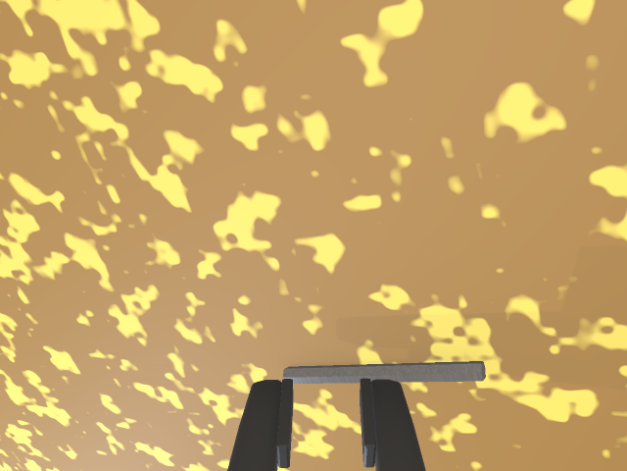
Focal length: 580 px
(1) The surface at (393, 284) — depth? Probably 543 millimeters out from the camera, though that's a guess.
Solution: Relative to the camera, the surface at (393, 284) sits at a depth of 133 millimeters.
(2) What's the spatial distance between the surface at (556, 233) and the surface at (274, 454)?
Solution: The segment joining the surface at (556, 233) and the surface at (274, 454) has a length of 72 millimeters.
